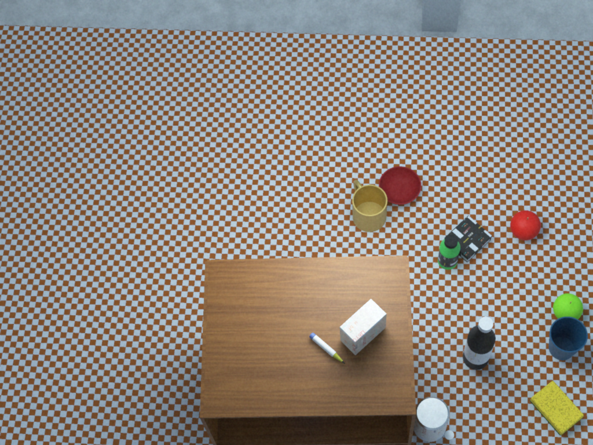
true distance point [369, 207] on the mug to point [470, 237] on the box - 0.26 metres.
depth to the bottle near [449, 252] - 2.6 metres.
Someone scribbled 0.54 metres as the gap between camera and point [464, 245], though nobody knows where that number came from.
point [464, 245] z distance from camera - 2.67 metres.
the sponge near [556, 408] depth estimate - 2.5 metres.
